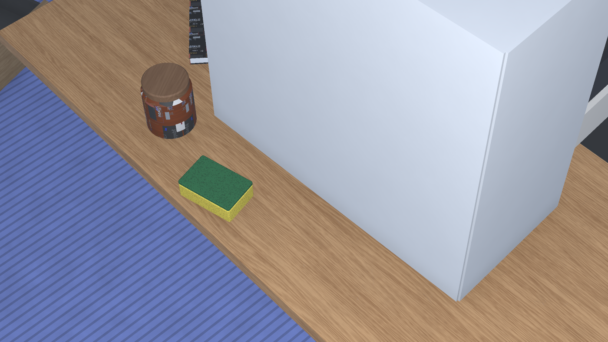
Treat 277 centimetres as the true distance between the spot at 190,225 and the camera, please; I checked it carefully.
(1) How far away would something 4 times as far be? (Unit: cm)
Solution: 1108 centimetres
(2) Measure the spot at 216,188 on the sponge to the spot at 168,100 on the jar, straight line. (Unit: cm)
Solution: 18 centimetres
